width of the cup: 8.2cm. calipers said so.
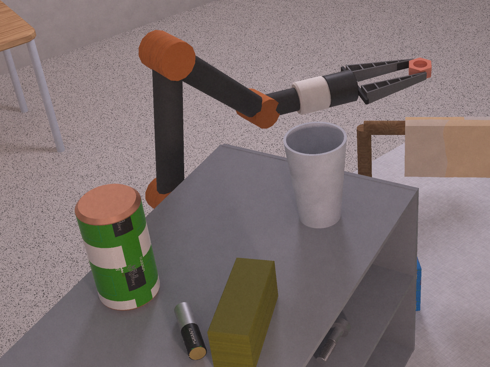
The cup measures 8.2cm across.
